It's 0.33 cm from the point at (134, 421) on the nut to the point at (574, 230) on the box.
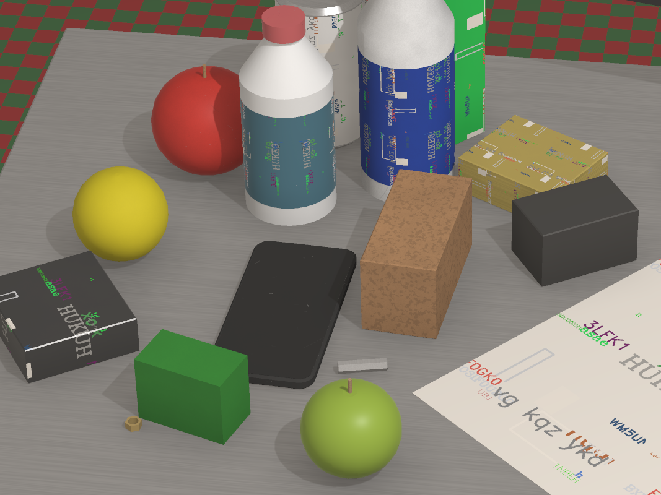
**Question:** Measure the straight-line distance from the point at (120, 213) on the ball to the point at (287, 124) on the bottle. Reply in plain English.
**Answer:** I'd say 0.13 m.

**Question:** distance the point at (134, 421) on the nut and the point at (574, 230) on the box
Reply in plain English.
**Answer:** About 0.33 m, going by the photo. Is 0.33 cm a typo?

